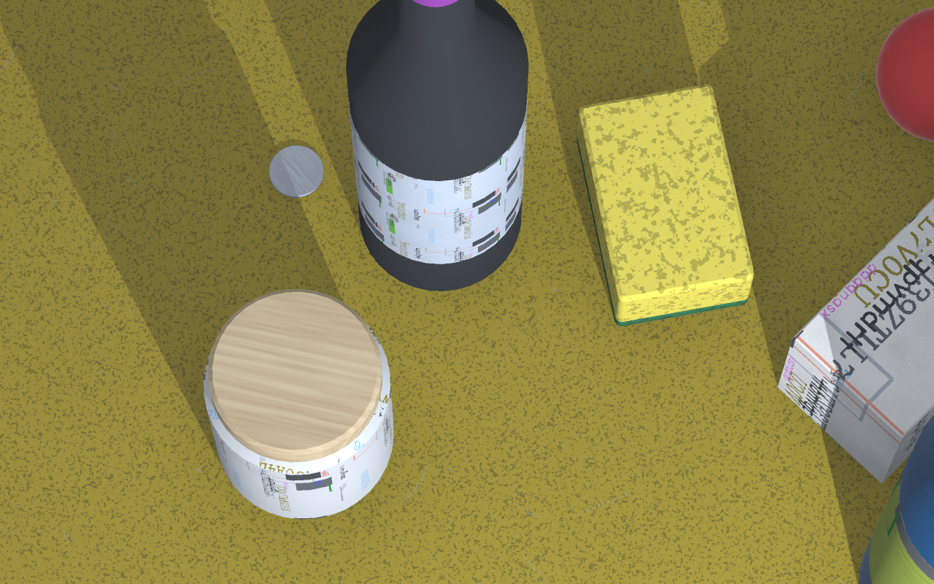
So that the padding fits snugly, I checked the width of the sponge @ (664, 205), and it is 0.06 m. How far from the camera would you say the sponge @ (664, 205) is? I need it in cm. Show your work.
Real size ≈ 6.0 cm (as stated)
Endpoints: (593, 219), (735, 189)
Size in pixels = √((735 − 593)² + (219 − 189)²) = 145 px
Focal length ≈ 3410 px
Distance = focal length × real size ÷ size in pixels = 3410 × 6.0 ÷ 145 = 141.1 cm
